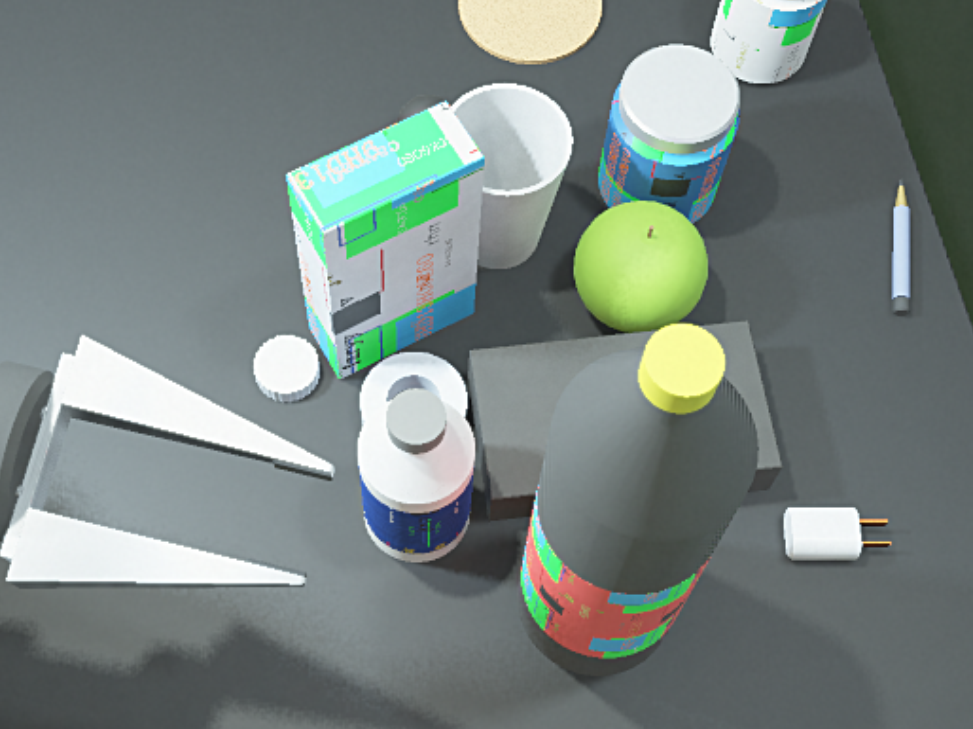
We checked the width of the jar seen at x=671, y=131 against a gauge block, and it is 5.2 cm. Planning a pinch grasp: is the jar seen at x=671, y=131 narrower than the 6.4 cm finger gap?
yep

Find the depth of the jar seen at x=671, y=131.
The camera is 61.4 cm from the jar seen at x=671, y=131.

